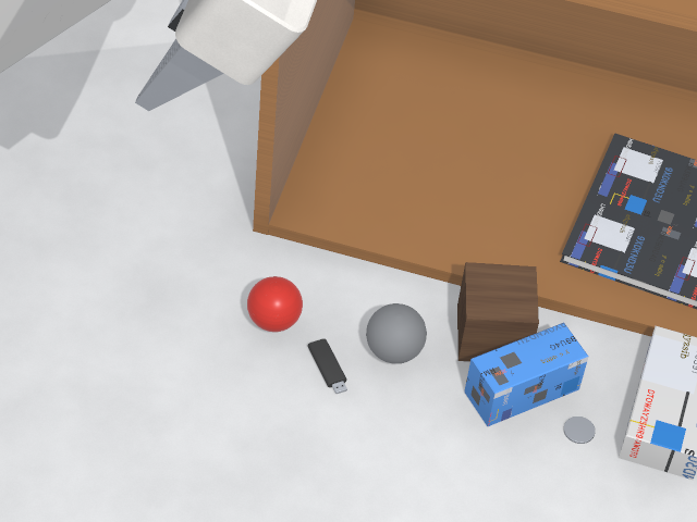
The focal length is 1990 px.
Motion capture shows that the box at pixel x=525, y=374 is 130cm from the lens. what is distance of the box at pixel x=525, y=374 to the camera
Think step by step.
Depth: about 130.0 cm (your figure)
No estimate is needed, so the answer is 130.0 cm.
